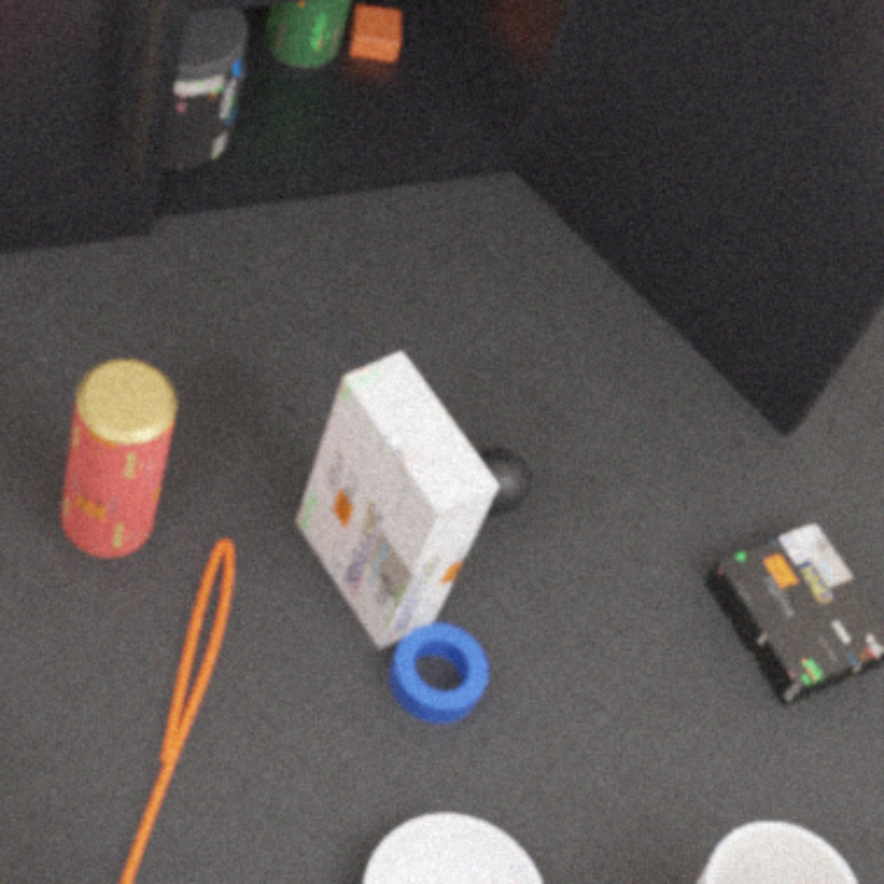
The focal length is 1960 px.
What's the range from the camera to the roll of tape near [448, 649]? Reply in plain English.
Its depth is about 111.6 cm.
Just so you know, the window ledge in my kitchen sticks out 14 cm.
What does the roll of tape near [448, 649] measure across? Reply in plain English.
5 cm, roughly.
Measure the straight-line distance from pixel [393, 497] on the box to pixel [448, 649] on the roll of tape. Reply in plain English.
Roughly 12.9 cm.
